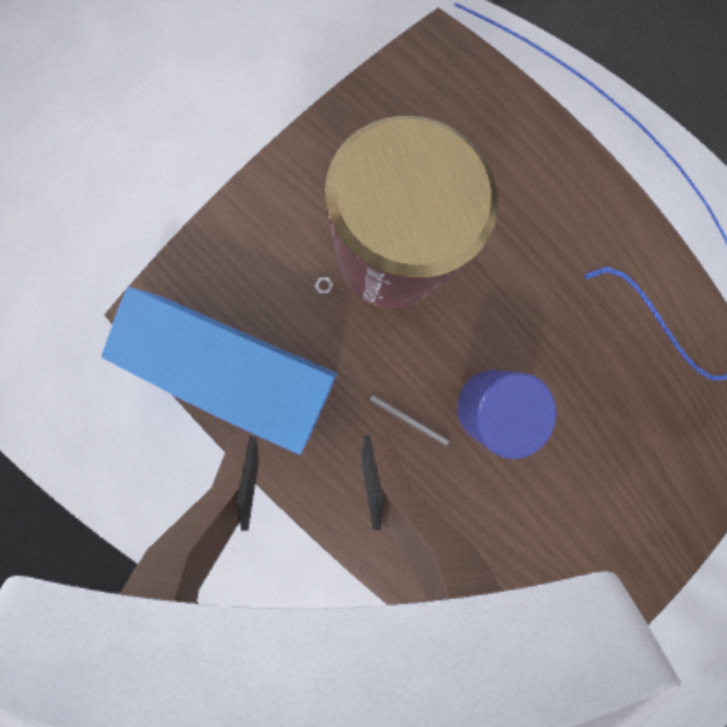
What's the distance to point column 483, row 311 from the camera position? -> Depth: 0.279 metres.
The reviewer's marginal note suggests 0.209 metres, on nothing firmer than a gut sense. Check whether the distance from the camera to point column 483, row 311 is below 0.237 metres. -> no
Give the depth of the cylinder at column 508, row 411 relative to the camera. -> Maybe 0.23 metres.
